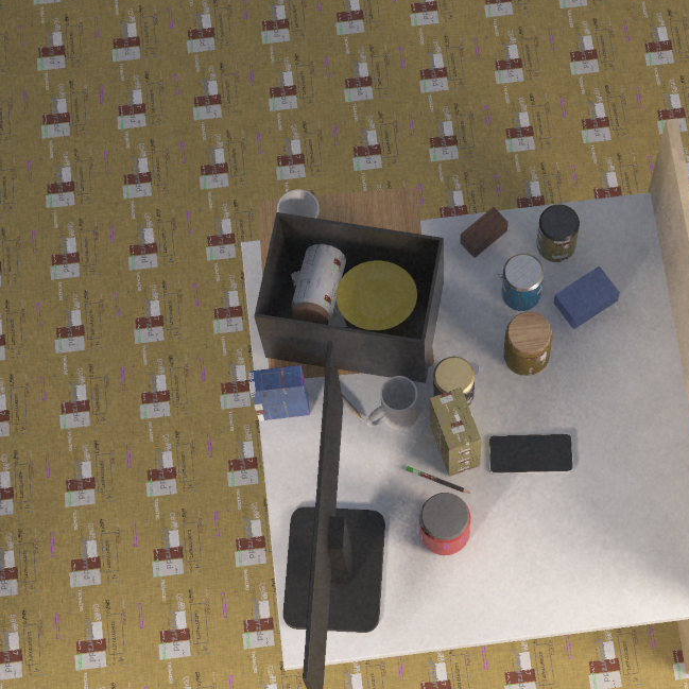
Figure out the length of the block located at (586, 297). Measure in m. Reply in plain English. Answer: Around 0.11 m, longest side.
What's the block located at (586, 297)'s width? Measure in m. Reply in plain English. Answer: Just about 0.07 m.
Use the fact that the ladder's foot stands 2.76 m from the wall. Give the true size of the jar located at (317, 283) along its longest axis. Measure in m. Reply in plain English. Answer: Maybe 0.15 m.
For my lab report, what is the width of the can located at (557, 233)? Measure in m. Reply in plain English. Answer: Probably around 0.07 m.
